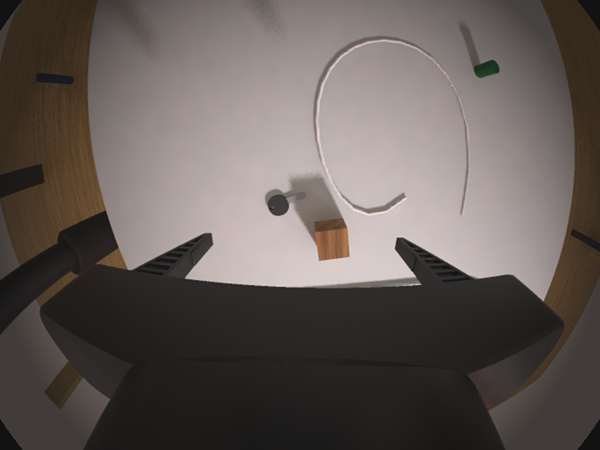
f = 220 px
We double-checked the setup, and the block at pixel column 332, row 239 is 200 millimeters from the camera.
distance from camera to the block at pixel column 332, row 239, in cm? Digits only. 20
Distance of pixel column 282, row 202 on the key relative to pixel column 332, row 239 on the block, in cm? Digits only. 6
